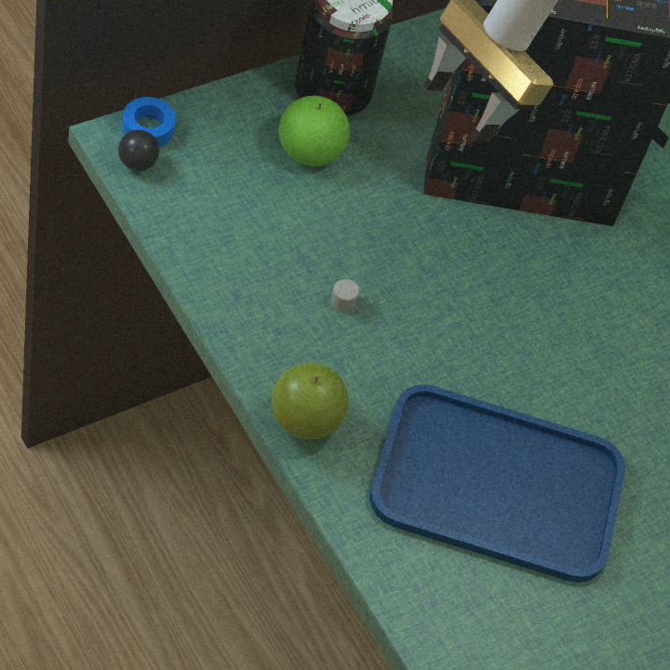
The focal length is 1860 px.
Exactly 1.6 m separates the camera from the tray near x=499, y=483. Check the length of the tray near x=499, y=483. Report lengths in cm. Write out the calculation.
Distance from the camera ≈ 160.0 cm (given)
Edge pixels: (383, 447), (615, 518)
Size in the image = √((615 − 383)² + (518 − 447)²) = 243 px
Actual size = distance from the camera × size in the image ÷ focal length = 160.0 × 243 ÷ 1860 = 20.9 cm
